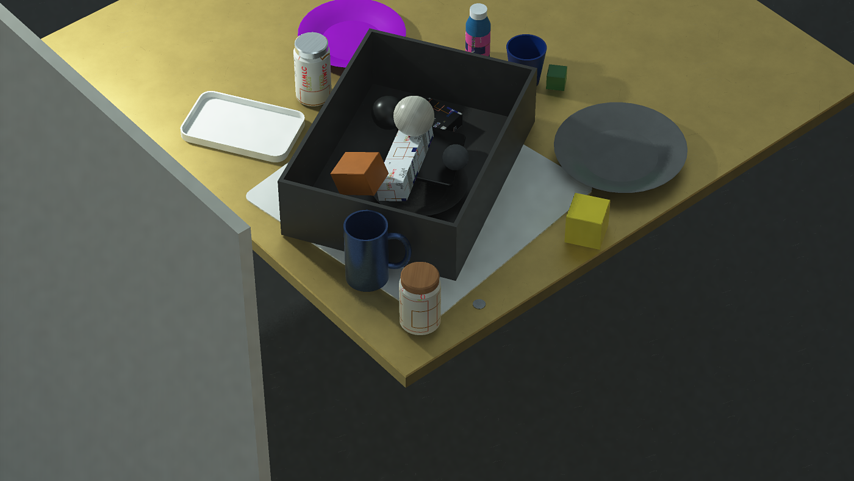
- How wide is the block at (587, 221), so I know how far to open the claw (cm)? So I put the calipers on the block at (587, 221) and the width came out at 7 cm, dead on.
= 7
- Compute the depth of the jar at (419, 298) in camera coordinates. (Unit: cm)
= 343
